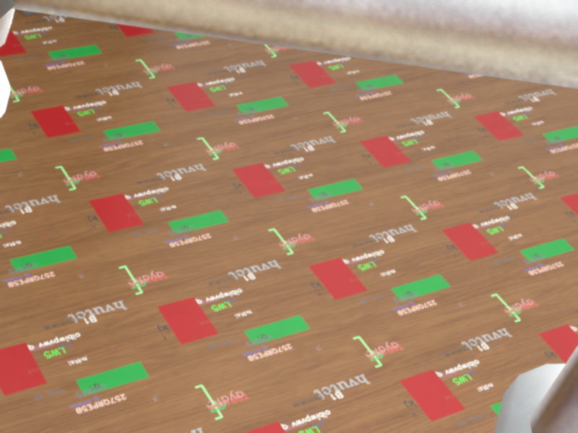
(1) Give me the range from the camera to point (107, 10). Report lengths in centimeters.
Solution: approximately 62.6 cm
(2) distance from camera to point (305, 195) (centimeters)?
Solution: approximately 230.2 cm
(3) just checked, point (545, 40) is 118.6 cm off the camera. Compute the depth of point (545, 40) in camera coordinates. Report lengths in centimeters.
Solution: 118.6 cm
